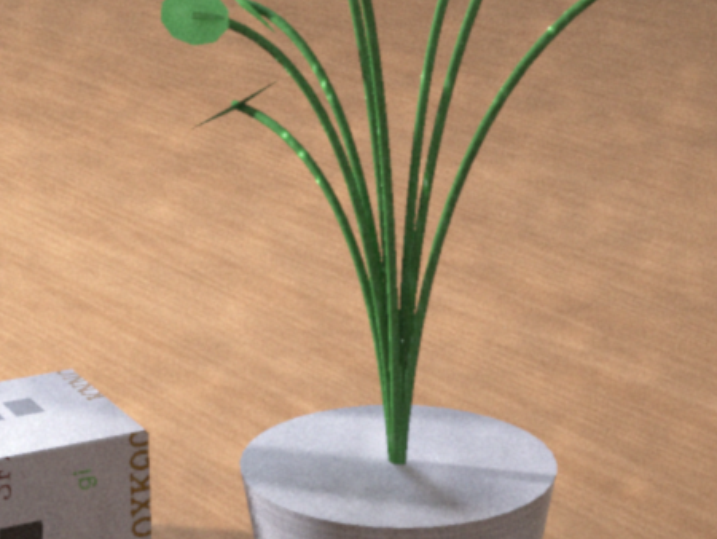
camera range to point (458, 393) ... 131 cm
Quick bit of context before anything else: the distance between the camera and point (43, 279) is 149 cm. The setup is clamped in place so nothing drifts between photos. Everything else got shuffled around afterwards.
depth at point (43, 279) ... 149 cm
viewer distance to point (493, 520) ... 88 cm
